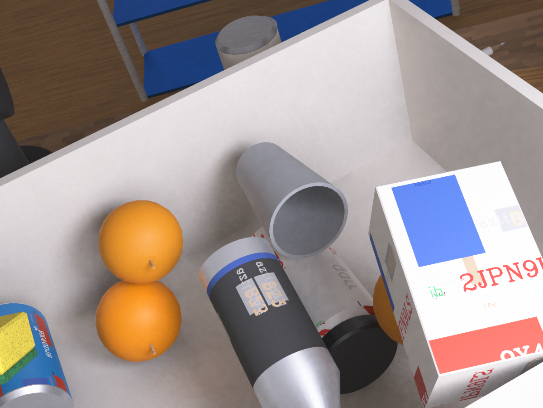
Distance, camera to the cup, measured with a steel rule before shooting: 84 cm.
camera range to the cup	84 cm
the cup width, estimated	7.4 cm
